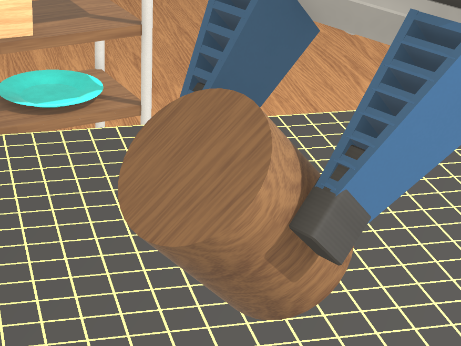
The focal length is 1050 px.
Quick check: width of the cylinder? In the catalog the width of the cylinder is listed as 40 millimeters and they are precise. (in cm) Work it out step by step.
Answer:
Real size = 4.0 cm, as given
No estimate is needed, so the answer is 4.0 cm.
